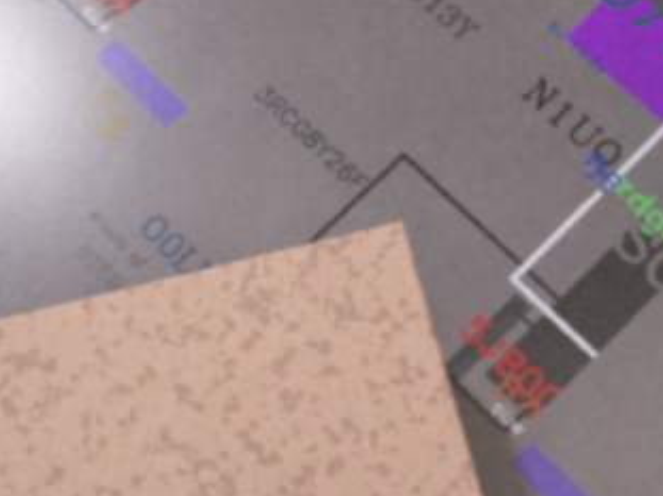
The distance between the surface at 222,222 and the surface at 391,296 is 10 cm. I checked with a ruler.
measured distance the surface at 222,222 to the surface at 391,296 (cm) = 10
